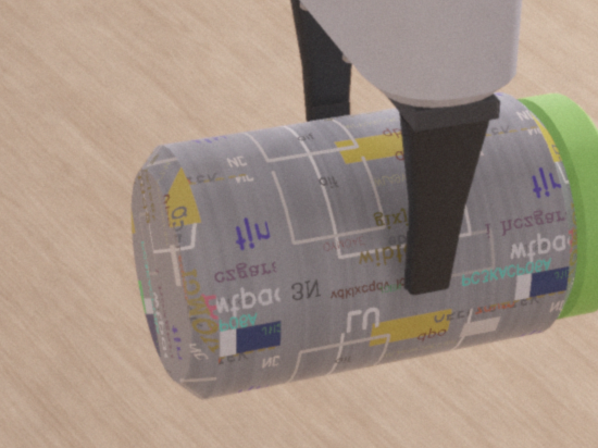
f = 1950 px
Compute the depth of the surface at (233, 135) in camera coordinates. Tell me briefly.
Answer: Somewhere near 55.3 centimetres.
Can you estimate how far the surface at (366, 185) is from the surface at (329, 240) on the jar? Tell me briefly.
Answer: About 2 centimetres.
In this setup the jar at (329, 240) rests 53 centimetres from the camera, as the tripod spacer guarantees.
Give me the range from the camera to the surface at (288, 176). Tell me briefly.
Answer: Depth: 53.5 centimetres.
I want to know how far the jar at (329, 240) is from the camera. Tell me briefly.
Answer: That's 53 centimetres.
